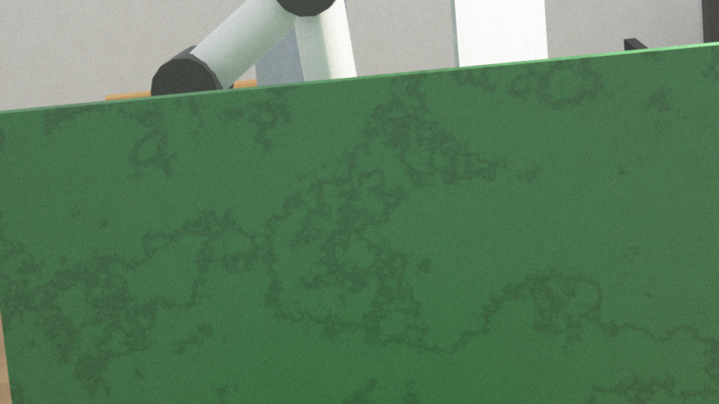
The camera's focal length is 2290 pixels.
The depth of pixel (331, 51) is 3.17m.
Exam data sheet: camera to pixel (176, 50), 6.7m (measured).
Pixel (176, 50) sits 6.7m from the camera.
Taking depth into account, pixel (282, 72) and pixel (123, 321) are 0.68m apart.
